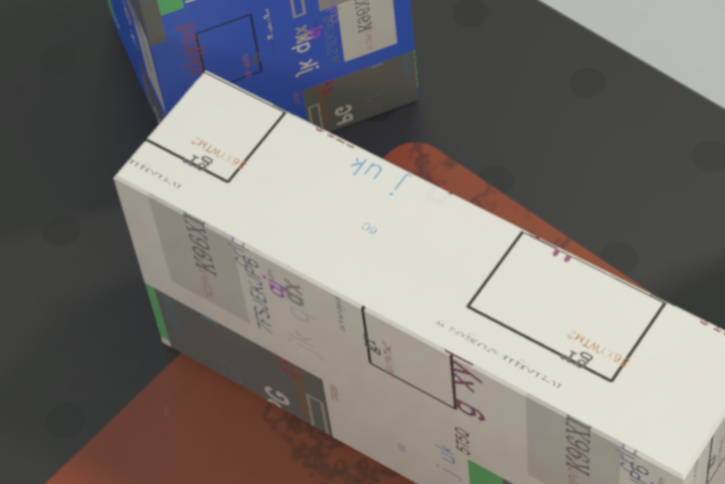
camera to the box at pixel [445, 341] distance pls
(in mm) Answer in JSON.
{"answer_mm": 531}
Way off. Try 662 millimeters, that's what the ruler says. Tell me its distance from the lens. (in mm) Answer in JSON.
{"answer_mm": 662}
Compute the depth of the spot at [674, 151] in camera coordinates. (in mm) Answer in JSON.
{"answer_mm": 821}
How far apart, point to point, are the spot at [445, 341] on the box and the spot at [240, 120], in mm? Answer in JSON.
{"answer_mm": 107}
